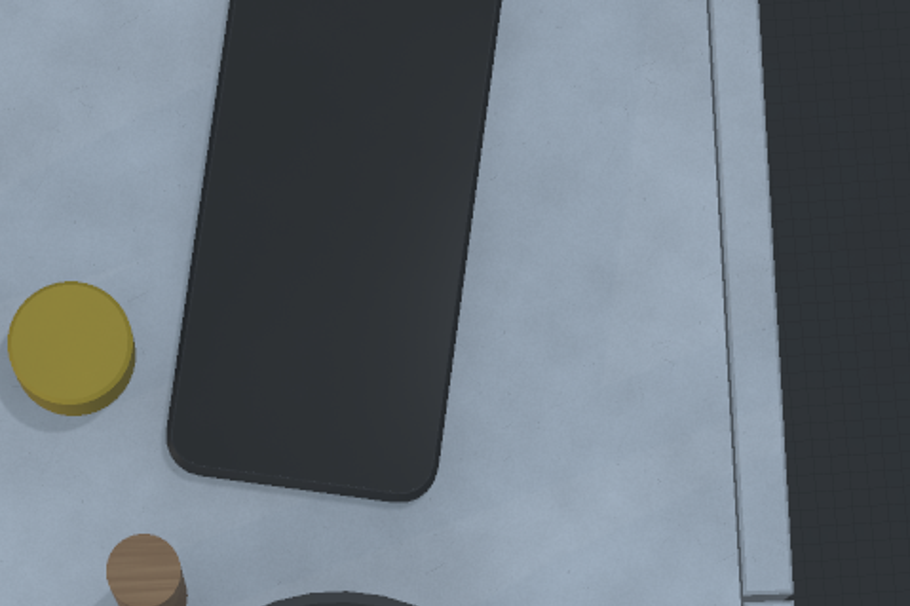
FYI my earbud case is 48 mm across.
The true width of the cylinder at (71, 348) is 35 mm.
